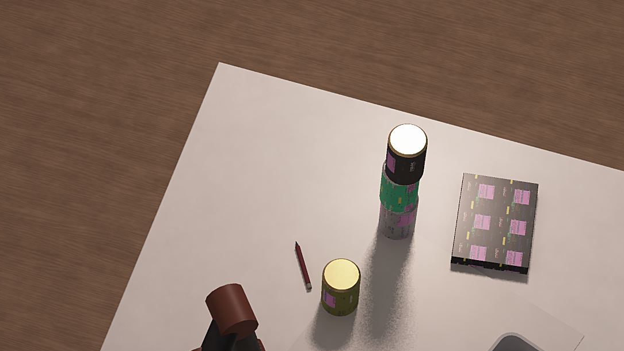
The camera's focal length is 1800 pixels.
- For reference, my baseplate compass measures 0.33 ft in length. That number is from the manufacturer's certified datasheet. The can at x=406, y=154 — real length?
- About 0.4 ft, I think.
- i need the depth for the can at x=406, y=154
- Its depth is about 10.9 ft.
